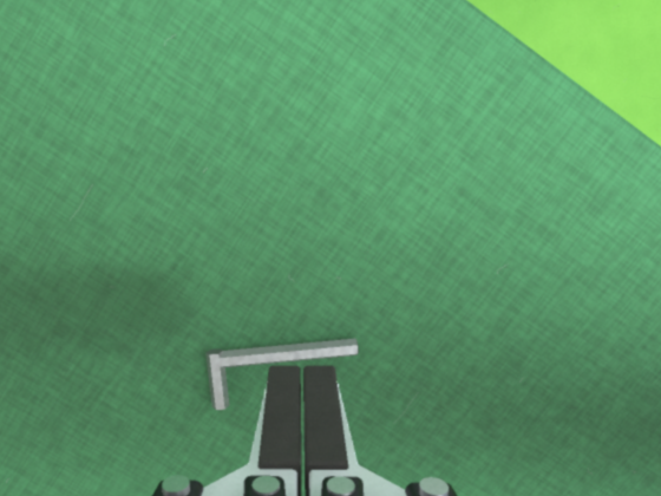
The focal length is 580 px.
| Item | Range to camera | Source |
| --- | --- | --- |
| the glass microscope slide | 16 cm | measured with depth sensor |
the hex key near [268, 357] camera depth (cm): 22.5
